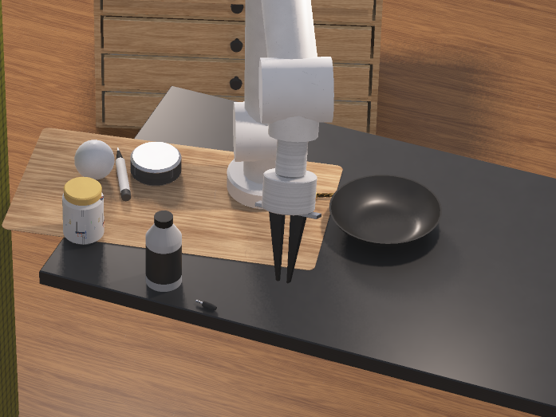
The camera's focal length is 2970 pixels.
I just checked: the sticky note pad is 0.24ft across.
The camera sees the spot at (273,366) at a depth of 19ft.
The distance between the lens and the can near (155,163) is 16ft.
